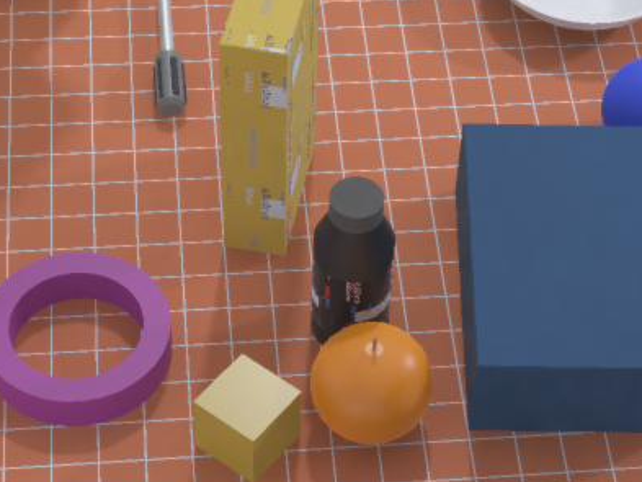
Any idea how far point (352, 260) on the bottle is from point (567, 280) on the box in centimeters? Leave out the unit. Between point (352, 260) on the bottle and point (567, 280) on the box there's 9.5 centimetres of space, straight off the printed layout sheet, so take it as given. 9.5
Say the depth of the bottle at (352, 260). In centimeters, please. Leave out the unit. 80.1
